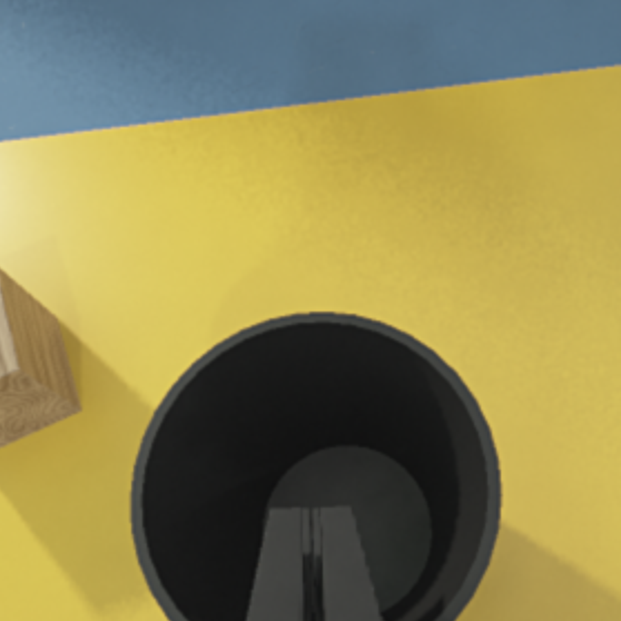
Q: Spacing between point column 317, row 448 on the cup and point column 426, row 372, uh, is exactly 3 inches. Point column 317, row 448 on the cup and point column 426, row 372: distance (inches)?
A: 3 inches
